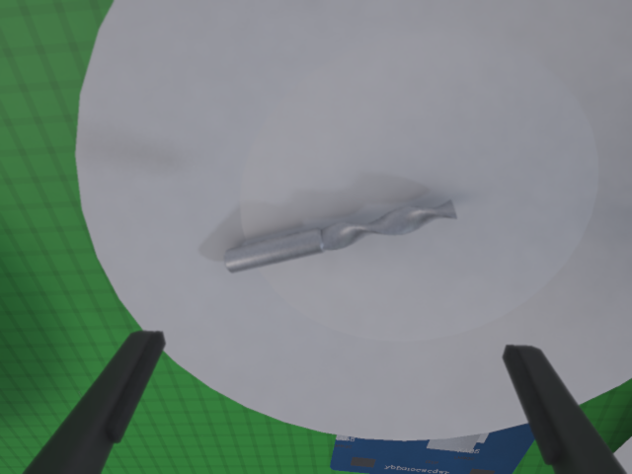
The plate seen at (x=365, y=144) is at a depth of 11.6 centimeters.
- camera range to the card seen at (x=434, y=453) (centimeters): 20
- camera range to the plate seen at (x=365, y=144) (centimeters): 11.6
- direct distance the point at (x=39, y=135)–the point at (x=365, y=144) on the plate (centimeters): 9.2
